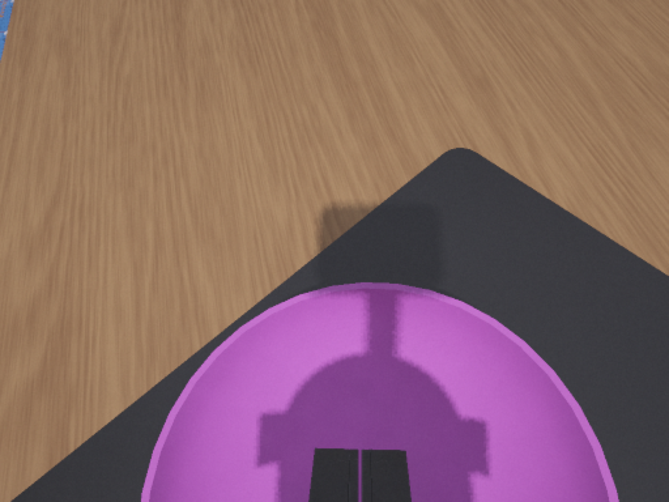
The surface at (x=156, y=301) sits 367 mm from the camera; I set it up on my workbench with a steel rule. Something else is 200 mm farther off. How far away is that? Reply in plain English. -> It works out to 567 mm.
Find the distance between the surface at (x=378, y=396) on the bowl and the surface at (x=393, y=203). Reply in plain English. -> Straight-line distance, the surface at (x=378, y=396) on the bowl to the surface at (x=393, y=203): 159 mm.
